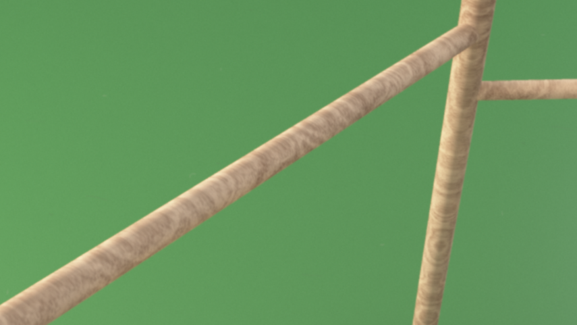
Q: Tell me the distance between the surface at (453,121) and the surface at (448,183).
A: 3 cm
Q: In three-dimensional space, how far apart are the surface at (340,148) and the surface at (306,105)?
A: 3 cm
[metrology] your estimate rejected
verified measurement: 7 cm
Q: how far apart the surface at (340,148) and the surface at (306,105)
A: 7 cm
